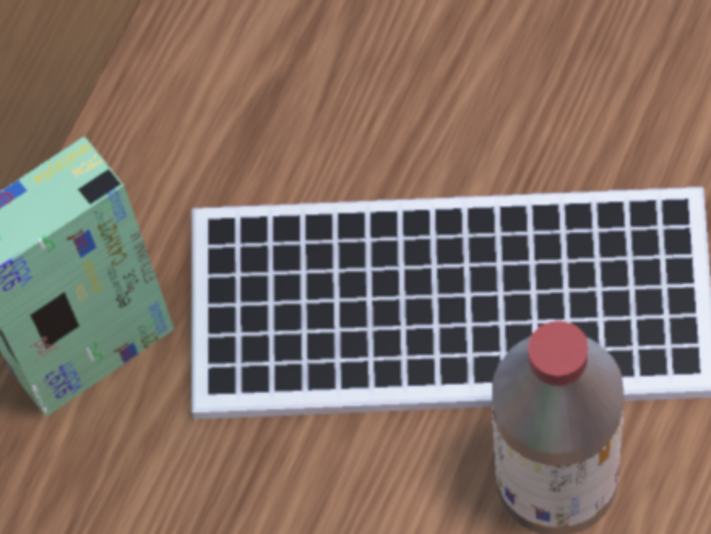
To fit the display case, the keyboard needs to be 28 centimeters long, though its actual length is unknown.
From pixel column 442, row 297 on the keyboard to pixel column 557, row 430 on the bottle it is 19 centimeters.
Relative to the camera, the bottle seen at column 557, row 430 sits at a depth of 124 centimeters.
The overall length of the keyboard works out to 30 centimeters.
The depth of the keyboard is 140 centimeters.
